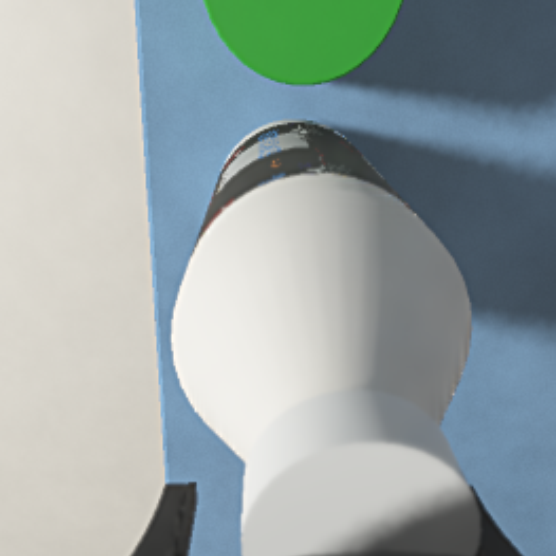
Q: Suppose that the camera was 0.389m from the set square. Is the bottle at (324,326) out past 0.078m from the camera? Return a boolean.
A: True
